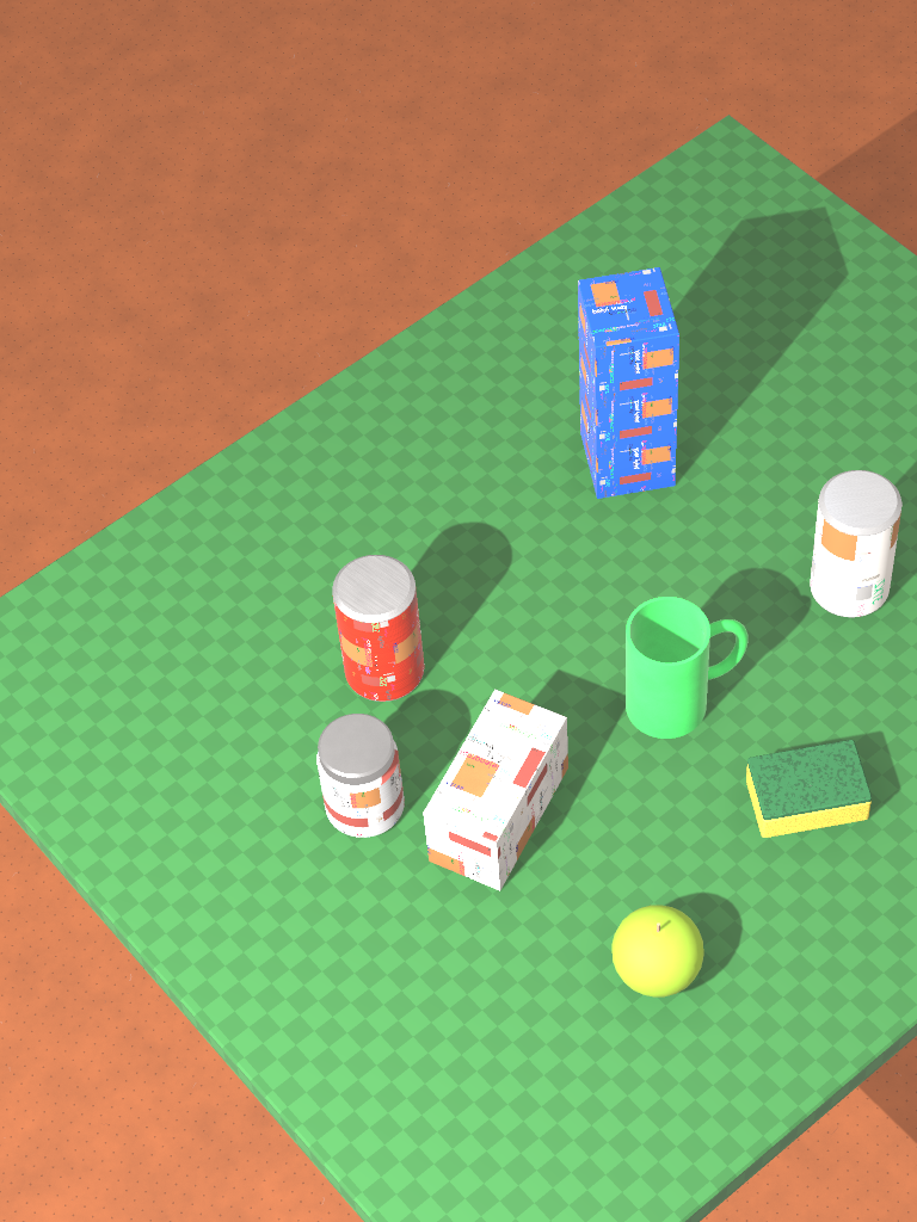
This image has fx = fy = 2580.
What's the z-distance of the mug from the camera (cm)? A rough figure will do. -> Around 202 centimeters.
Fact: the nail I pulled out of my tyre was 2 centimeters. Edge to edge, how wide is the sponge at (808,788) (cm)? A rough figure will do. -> Just about 6 centimeters.
